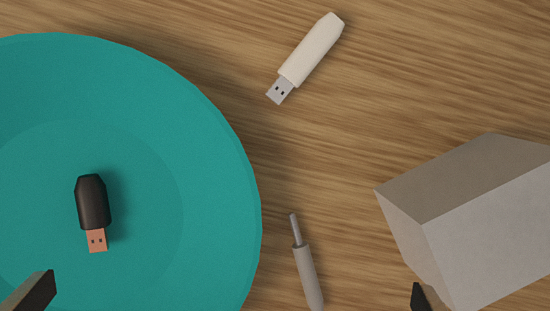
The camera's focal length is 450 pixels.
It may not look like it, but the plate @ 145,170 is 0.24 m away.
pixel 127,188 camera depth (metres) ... 0.24
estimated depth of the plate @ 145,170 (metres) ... 0.24
